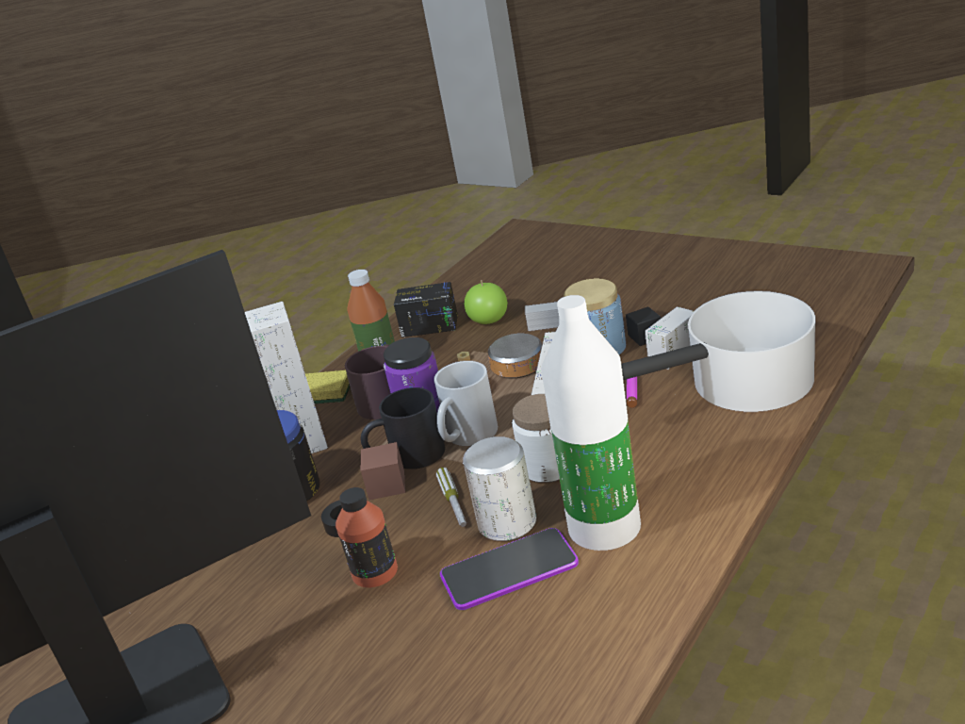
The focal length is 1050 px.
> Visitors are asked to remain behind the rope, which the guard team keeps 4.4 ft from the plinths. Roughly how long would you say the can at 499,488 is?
Approx. 0.4 ft.
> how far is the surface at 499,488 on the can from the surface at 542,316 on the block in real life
Approx. 1.7 ft.
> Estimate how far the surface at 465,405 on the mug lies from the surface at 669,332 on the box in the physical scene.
Approx. 1.1 ft.
